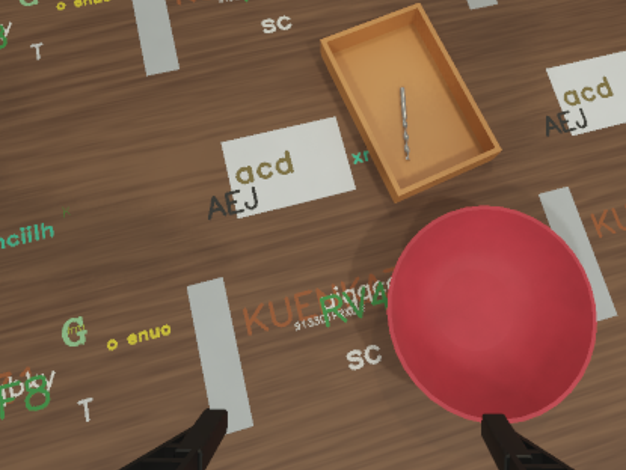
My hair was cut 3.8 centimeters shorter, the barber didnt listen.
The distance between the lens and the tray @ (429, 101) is 39 centimeters.
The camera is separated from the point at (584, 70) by 39 centimeters.
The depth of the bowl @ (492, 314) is 36 centimeters.
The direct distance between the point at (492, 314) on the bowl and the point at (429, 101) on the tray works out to 20 centimeters.
